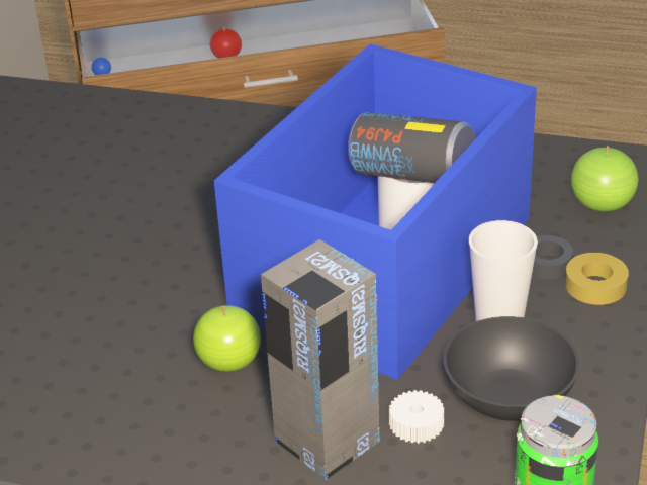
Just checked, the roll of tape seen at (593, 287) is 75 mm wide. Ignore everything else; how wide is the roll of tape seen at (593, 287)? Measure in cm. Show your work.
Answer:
Actual size ≈ 7.5 cm (from the question)
Answer: 7.5 cm
